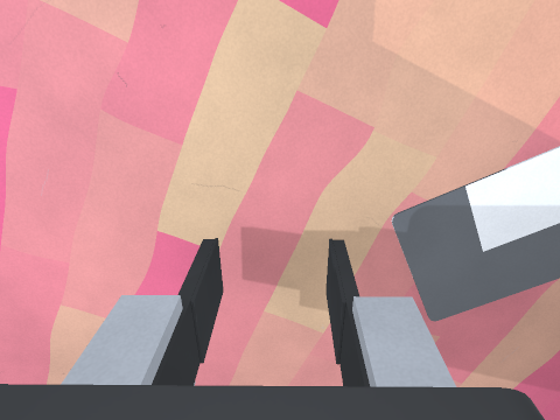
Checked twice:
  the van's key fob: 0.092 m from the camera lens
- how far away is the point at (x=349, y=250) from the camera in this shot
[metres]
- 0.124 m
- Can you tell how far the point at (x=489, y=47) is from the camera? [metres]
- 0.096 m
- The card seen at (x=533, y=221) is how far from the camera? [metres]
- 0.118 m
